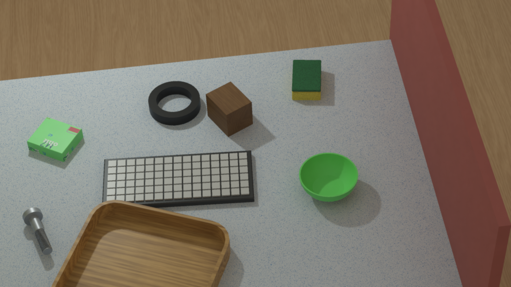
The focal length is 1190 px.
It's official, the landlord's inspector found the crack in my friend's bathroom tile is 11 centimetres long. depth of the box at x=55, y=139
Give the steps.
Physical span ≈ 9.2 cm
Endpoints: (34, 132), (76, 146)
Apparent span = √((76 − 34)² + (146 − 132)²) = 44 px
Distance = focal length × physical span / apparent span = 1190 × 9.2 / 44 = 248.8 cm
